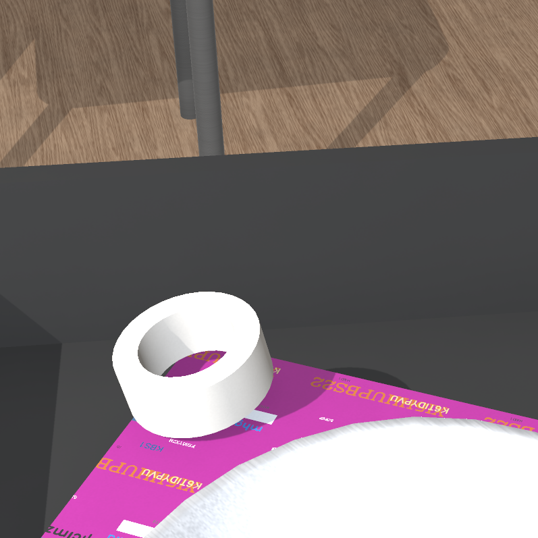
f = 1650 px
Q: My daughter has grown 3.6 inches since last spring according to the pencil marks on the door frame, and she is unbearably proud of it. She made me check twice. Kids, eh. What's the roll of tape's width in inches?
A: 1.9
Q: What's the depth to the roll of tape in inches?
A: 20.1
